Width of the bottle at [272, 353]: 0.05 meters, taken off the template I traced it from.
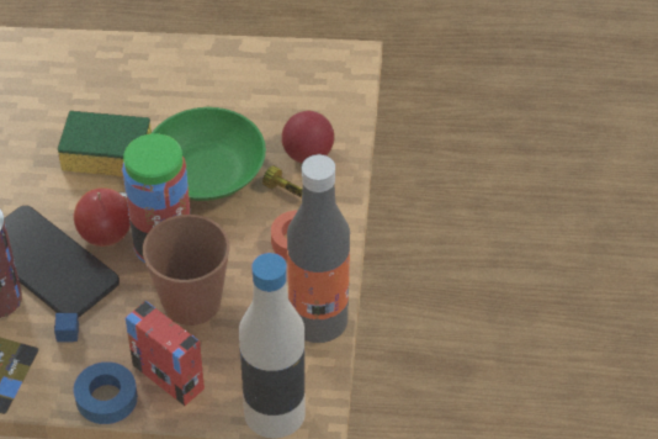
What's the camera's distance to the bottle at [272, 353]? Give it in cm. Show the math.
Actual span = 5.0 cm (as stated)
Edges: (240, 346), (303, 344)
Span in the image = sqrt((303 - 240)^2 + (346 - 344)^2) = 63 px
Focal length: about 1650 px
Distance from the camera = focal length * actual span / span in the image = 1650 * 5.0 / 63 = 131.0 cm
